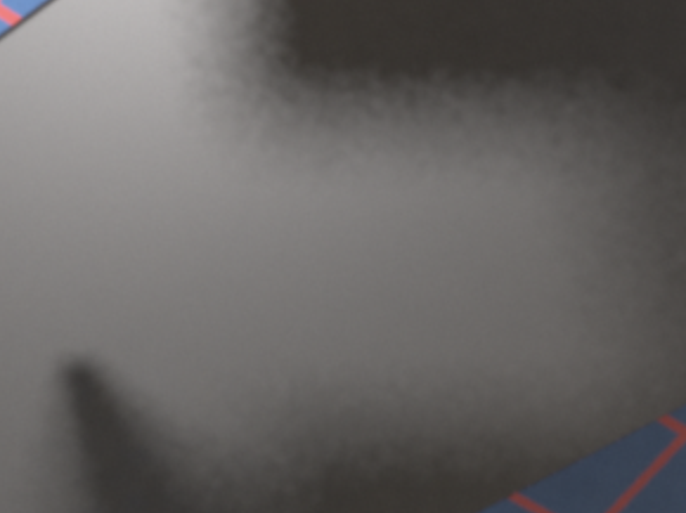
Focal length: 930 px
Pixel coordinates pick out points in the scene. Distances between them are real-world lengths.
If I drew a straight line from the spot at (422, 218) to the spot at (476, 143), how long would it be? Around 1.3 centimeters
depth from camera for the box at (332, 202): Around 13.2 centimeters
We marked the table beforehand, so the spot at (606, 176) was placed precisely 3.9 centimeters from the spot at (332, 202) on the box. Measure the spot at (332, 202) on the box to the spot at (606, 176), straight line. 3.9 centimeters
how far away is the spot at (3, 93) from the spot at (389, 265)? Around 6 centimeters
